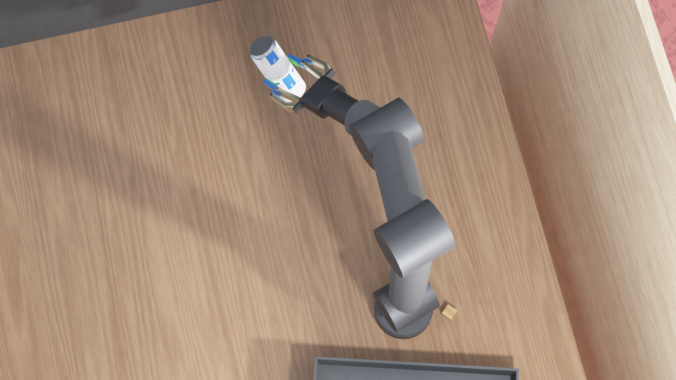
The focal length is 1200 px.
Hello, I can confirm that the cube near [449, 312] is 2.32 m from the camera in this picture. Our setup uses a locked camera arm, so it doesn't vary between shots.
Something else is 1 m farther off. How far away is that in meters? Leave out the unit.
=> 3.32
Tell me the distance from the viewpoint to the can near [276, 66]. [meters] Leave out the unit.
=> 2.14
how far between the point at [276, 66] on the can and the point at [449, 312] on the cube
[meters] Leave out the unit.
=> 0.59
